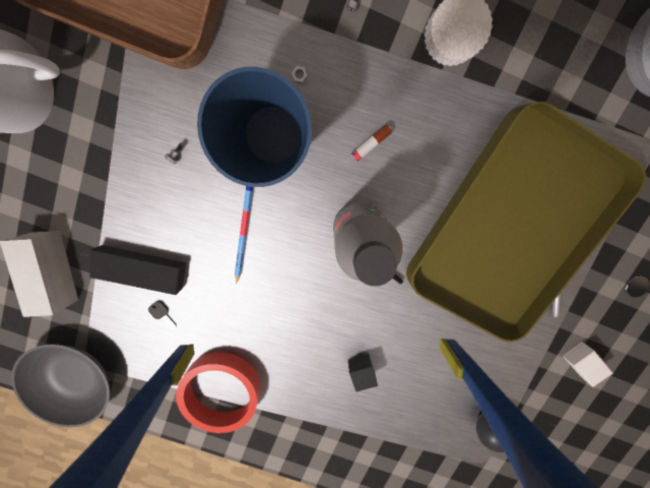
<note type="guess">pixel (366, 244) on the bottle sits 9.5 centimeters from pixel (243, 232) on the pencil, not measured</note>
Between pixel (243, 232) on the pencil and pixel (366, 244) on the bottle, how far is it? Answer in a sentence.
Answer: Measured point to point, pixel (366, 244) on the bottle and pixel (243, 232) on the pencil are 16.4 centimeters apart.
